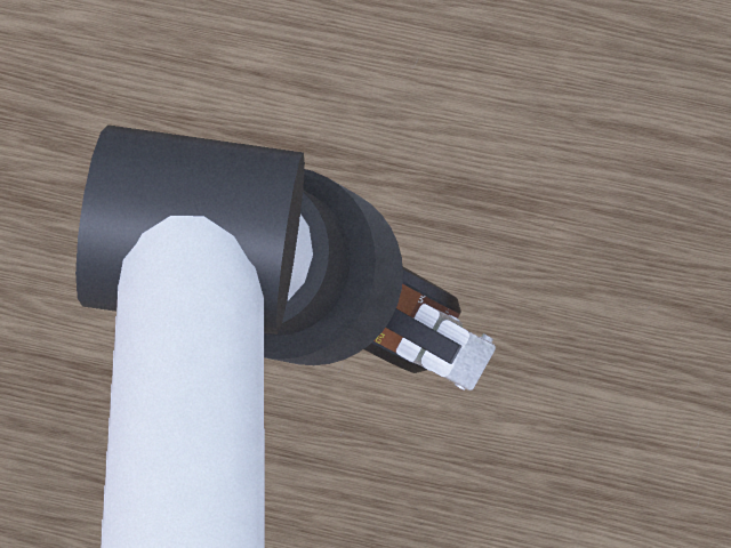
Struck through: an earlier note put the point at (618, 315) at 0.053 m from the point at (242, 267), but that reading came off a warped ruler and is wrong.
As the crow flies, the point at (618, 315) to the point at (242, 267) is 1.463 m.
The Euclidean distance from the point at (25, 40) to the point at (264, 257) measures 1.584 m.
